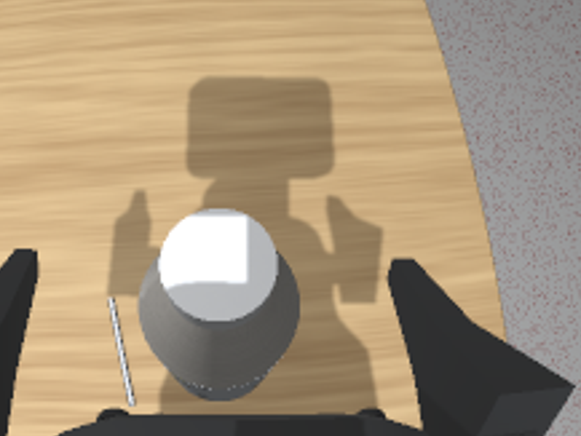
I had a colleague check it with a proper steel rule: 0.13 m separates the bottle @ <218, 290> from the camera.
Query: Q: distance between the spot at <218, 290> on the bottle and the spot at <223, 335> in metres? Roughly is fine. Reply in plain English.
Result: 0.02 m
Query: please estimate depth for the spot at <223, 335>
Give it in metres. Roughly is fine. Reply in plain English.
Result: It's 0.15 m away.
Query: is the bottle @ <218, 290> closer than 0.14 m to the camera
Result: yes
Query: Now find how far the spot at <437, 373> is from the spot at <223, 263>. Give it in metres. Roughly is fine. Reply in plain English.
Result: Straight line: 0.05 m.
